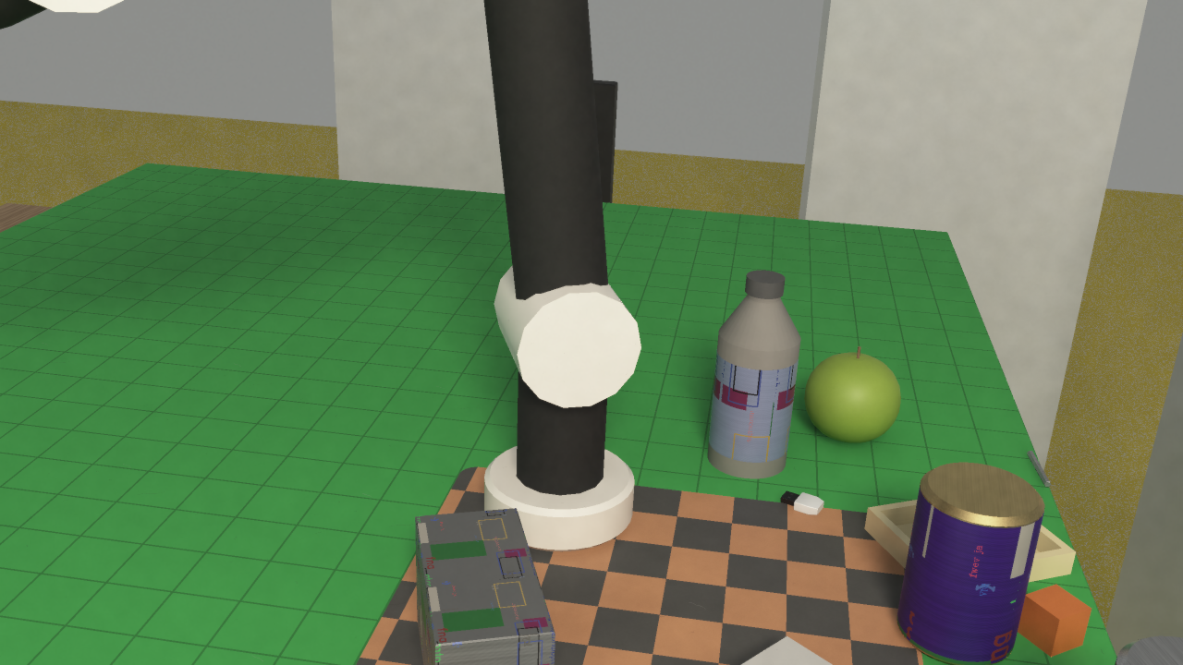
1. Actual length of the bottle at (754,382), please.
6.6 inches
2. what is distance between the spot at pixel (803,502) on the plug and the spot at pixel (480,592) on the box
13 inches
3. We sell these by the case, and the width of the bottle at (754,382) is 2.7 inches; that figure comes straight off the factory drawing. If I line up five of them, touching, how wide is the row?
13.5 inches
